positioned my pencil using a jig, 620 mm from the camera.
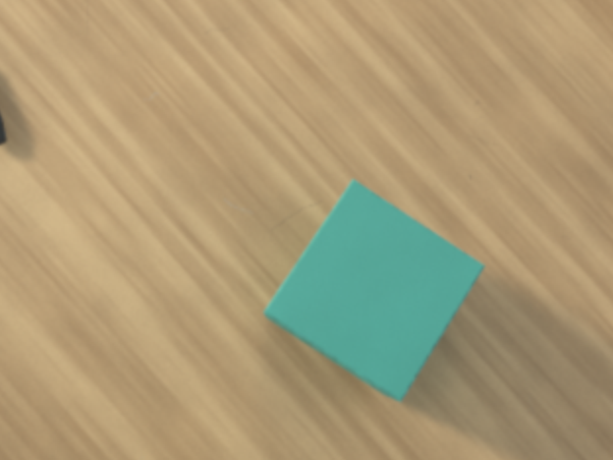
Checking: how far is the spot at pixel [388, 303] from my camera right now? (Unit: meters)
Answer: Approximately 0.22 m
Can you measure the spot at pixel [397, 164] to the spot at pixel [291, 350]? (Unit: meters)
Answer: Approximately 0.069 m
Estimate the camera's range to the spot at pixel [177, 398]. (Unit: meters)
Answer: Approximately 0.258 m
